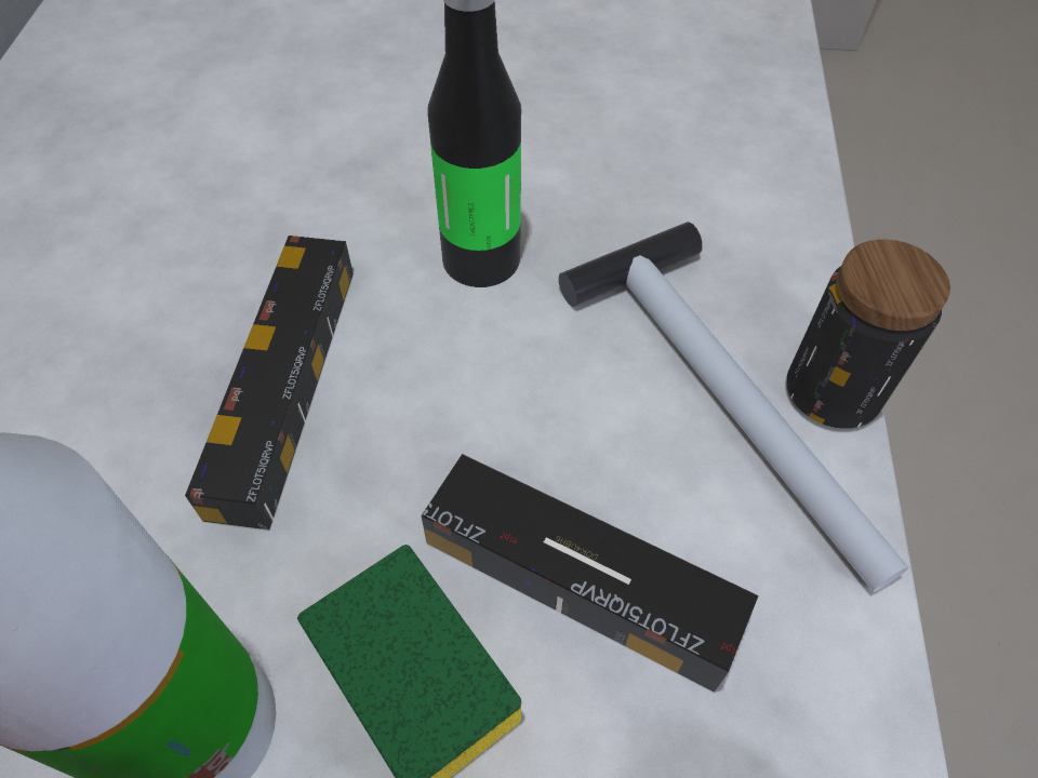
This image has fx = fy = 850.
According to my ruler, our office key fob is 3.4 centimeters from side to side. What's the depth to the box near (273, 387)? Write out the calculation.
Actual size ~ 5.2 cm
Endpoints: (235, 368), (313, 394)
Size in pixels = sqrt((313 - 235)**2 + (394 - 368)**2) = 82 px
Depth = focal length * actual size / size in pixels = 850 * 5.2 / 82 = 53.9 cm
